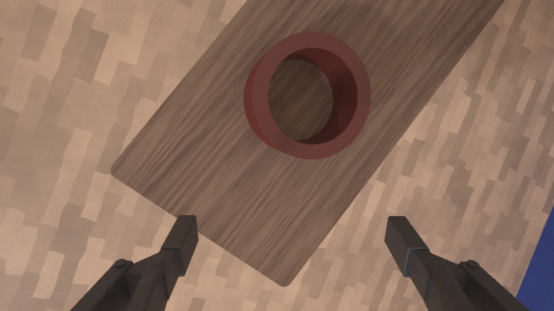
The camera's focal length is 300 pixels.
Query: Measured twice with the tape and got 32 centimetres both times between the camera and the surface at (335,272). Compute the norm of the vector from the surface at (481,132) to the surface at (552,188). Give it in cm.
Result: 14.1
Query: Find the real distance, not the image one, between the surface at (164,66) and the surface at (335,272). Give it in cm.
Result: 26.4
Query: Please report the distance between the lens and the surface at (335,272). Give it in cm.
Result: 32
